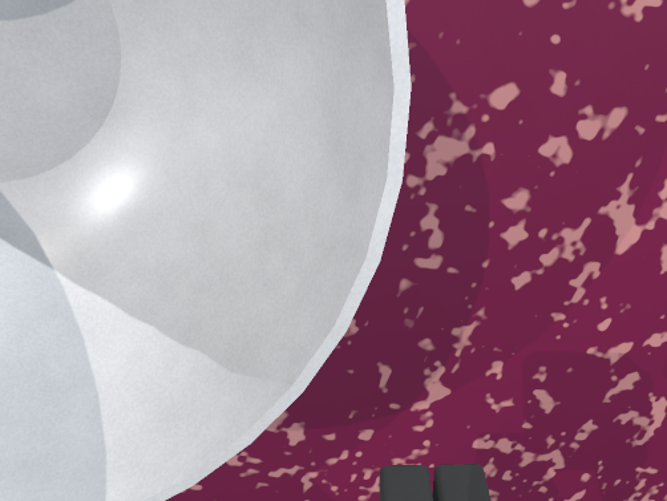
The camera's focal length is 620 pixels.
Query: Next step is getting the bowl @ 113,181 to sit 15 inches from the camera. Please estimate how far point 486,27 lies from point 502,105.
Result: 1 inch
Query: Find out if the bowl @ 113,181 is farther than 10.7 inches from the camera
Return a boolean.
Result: false
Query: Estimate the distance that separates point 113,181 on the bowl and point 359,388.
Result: 4.9 inches
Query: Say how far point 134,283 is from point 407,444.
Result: 5.7 inches
